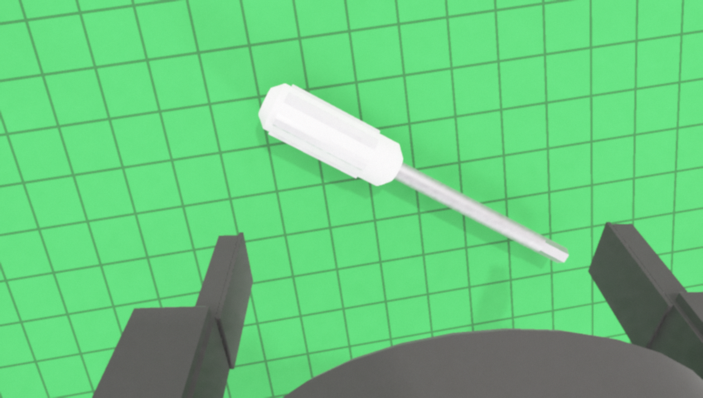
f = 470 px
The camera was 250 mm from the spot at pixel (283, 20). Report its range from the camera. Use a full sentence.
The spot at pixel (283, 20) is at a depth of 250 mm.
